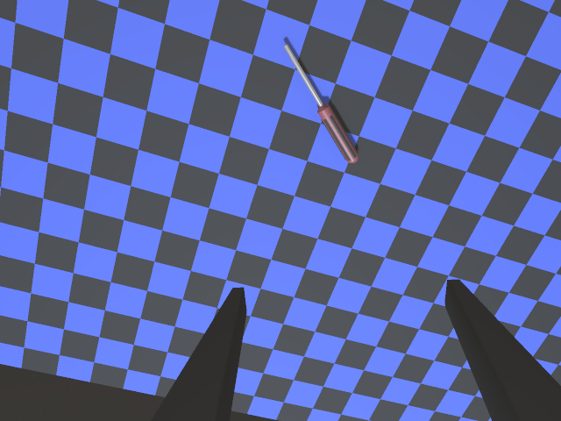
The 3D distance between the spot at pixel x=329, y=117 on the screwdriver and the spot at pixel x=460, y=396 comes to 36 cm.
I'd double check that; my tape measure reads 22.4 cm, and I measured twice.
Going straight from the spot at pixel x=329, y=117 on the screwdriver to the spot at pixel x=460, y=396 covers 22.4 cm.
